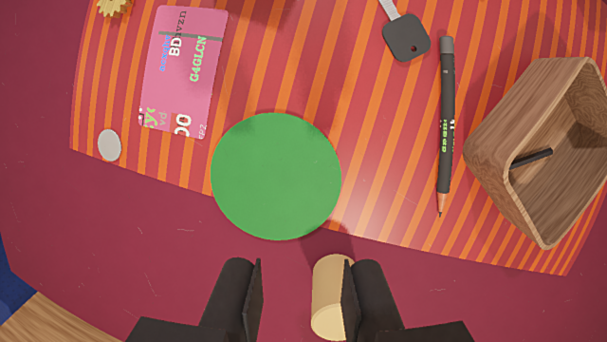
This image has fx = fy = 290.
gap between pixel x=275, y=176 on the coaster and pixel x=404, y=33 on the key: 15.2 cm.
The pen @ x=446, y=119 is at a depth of 20.6 cm.
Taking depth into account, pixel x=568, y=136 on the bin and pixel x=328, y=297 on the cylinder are 28.3 cm apart.
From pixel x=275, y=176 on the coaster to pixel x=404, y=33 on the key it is 15.2 cm.
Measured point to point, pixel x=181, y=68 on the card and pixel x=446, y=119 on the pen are 21.7 cm apart.
